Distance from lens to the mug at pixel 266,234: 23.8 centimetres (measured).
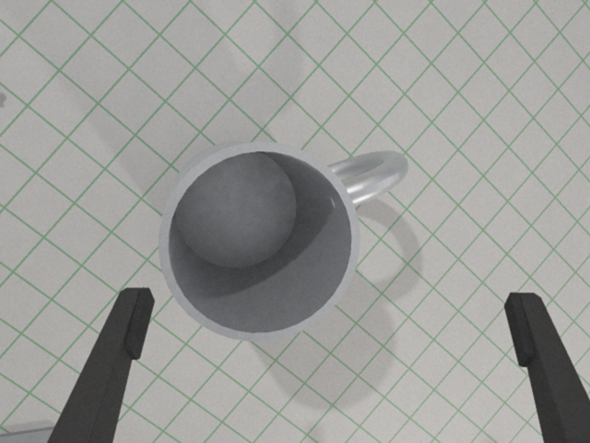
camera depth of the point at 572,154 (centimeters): 26.6
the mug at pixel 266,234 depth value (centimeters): 23.8
